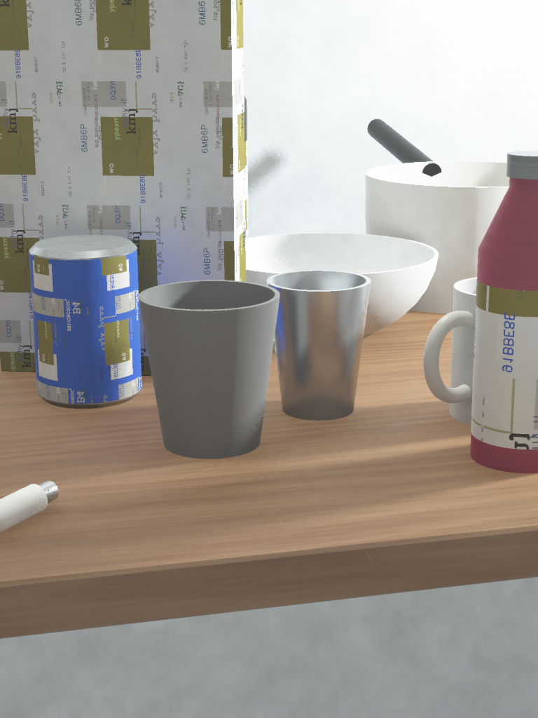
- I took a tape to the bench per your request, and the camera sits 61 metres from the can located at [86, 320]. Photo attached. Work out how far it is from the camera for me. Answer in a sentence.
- Roughly 0.844 metres. The 61 metres figure must have the wrong number or unit.
